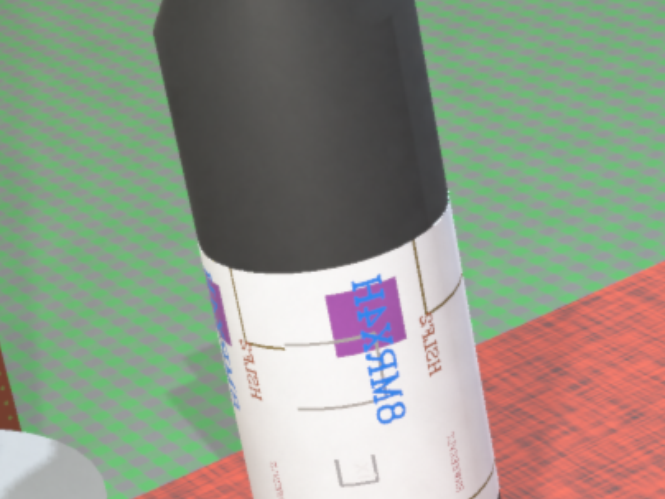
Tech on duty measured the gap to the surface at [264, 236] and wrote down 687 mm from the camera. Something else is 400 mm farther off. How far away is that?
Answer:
1087 mm
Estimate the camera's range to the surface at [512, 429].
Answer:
about 845 mm
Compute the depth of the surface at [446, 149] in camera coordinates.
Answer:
about 2636 mm
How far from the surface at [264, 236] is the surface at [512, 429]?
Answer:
about 184 mm
